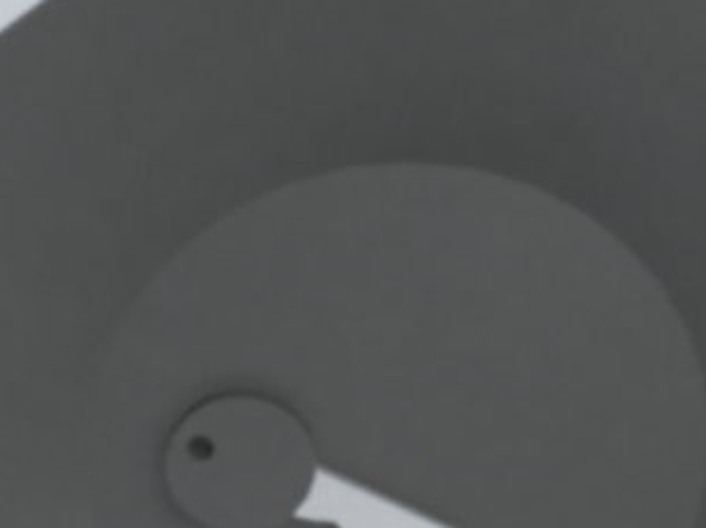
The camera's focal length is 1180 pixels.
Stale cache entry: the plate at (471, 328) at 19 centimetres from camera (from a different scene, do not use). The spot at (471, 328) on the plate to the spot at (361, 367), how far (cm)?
Roughly 1.7 centimetres in a straight line.
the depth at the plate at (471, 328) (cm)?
That's 16.9 centimetres.
